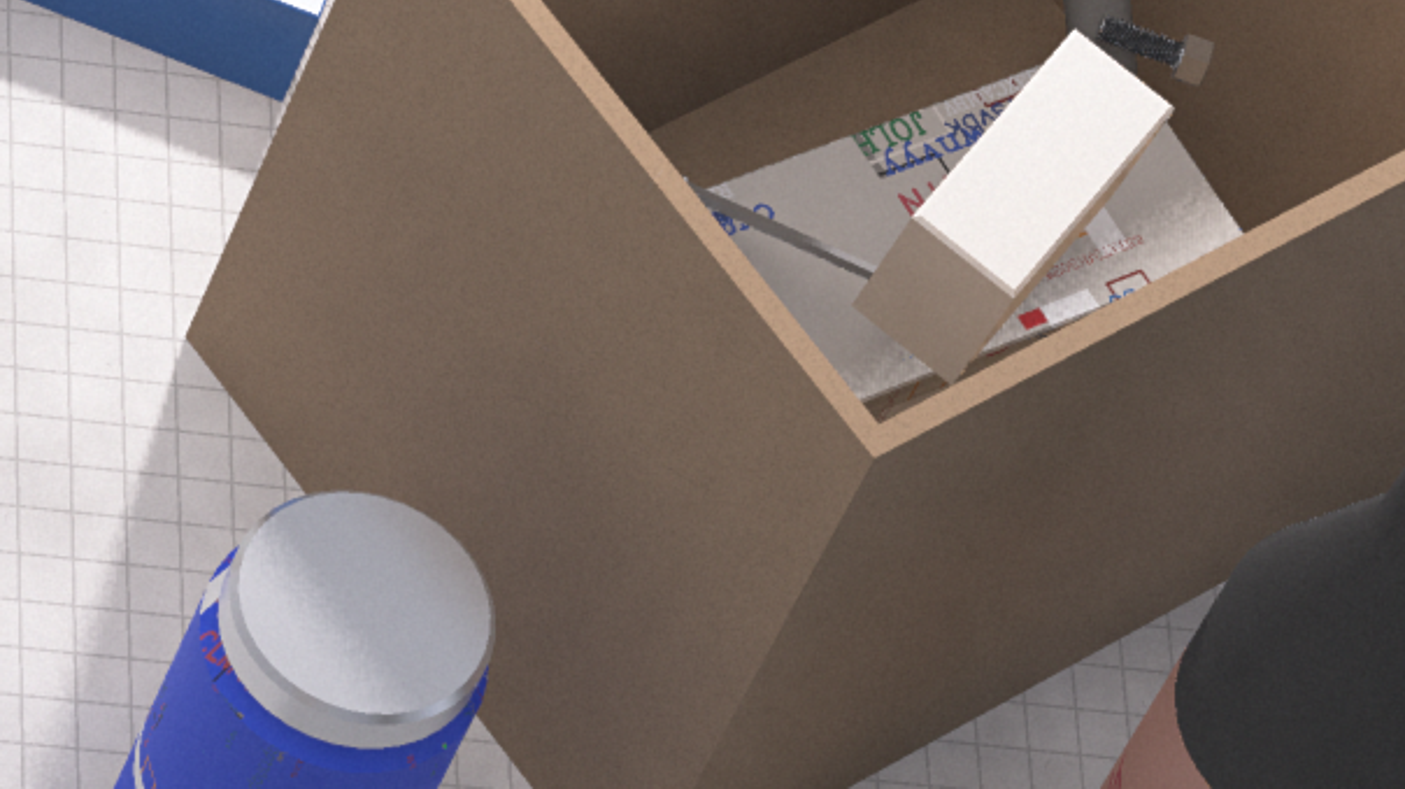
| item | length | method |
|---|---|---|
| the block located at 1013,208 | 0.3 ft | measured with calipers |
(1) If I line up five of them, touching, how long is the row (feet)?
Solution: 1.5
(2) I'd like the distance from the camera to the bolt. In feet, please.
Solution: 8.7
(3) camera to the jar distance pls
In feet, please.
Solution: 7.9
